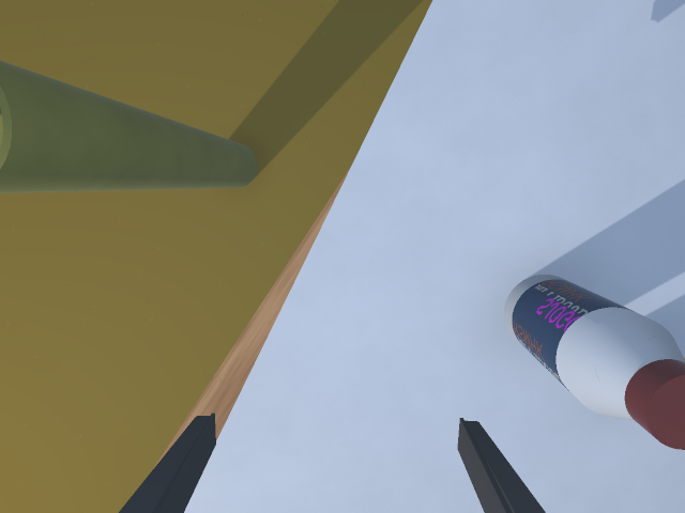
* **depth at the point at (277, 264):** 89.8 cm
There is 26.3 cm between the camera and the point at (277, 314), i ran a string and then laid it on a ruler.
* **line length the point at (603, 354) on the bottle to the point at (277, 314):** 17.3 cm
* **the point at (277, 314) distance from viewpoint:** 26.3 cm
